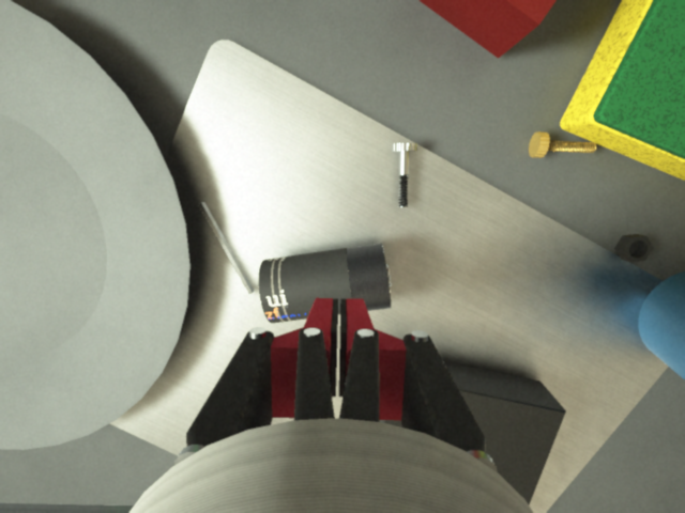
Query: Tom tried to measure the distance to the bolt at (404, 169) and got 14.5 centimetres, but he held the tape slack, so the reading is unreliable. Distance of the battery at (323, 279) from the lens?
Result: Roughly 17.1 centimetres
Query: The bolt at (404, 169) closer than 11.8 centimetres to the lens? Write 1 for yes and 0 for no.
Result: 0
